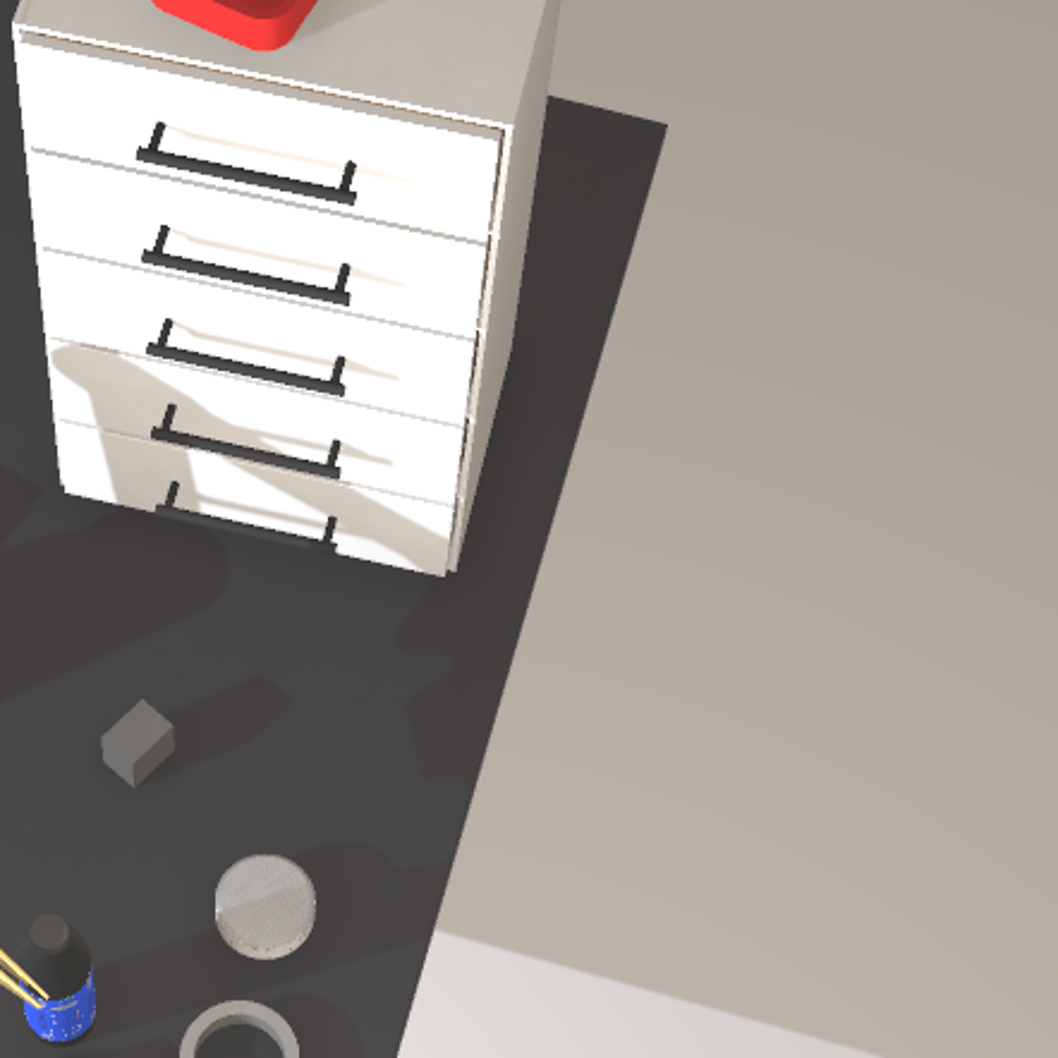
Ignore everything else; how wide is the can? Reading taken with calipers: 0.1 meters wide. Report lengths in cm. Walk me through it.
Actual size: about 10.0 cm (from the question)
No estimate is needed, so the answer is 10.0 cm.
